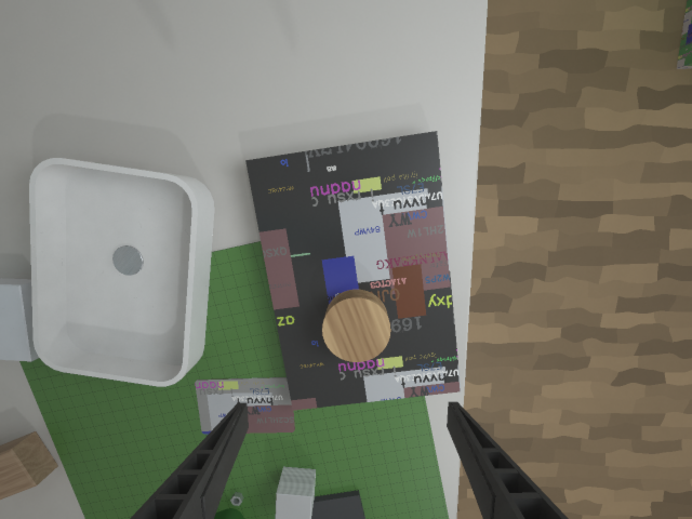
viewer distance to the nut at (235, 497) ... 32.2 centimetres.
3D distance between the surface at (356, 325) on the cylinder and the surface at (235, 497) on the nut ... 22 centimetres.
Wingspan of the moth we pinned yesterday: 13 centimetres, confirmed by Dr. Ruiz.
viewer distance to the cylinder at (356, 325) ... 24.9 centimetres.
